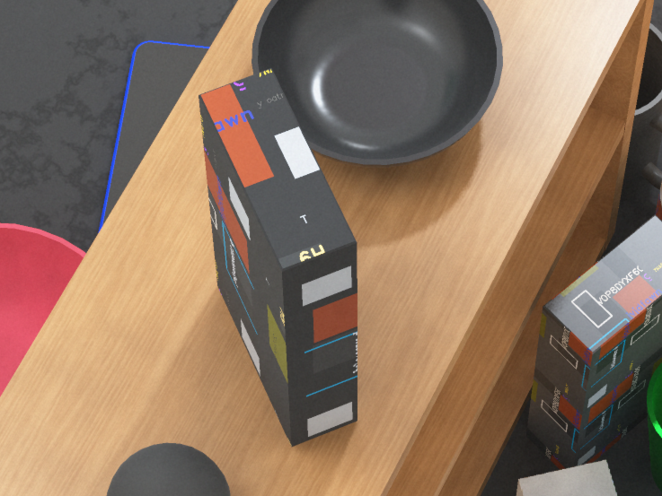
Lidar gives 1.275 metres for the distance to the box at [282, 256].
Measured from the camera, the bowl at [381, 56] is 1.55 metres away.
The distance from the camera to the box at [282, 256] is 1.275 metres.
